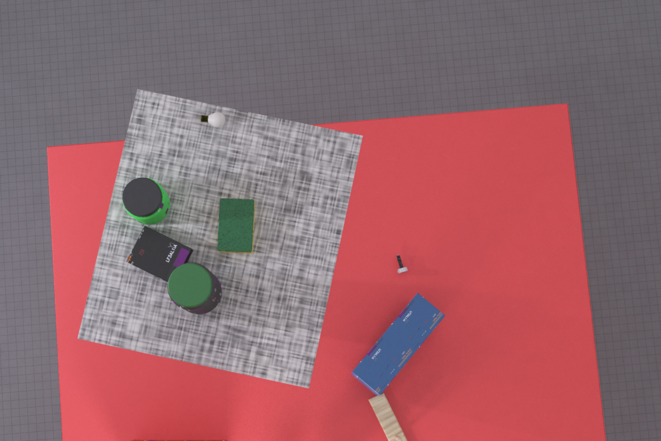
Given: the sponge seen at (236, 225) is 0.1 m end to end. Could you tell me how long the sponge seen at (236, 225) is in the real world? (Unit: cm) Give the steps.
Real size ≈ 10.0 cm (as stated)
So the length is 10.0 cm.
